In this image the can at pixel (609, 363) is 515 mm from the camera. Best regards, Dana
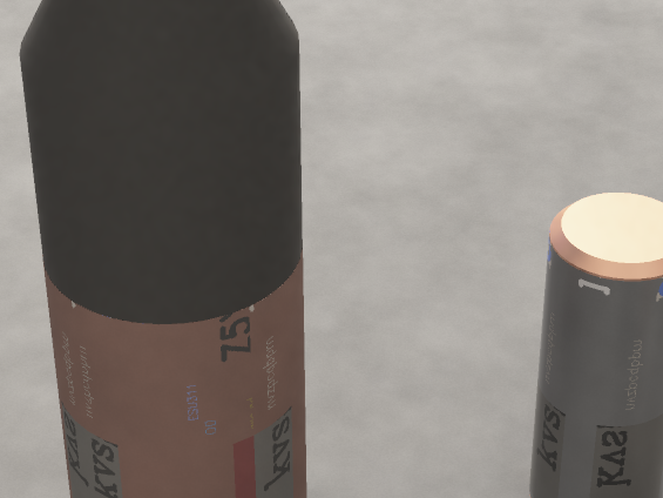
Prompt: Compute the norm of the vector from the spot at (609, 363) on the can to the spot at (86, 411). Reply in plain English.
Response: The 3D distance between the spot at (609, 363) on the can and the spot at (86, 411) comes to 146 mm.

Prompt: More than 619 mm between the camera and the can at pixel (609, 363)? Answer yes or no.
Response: no

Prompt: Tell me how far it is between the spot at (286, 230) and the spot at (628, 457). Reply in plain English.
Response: In the real scene, the spot at (286, 230) and the spot at (628, 457) are separated by 140 mm, point to point.

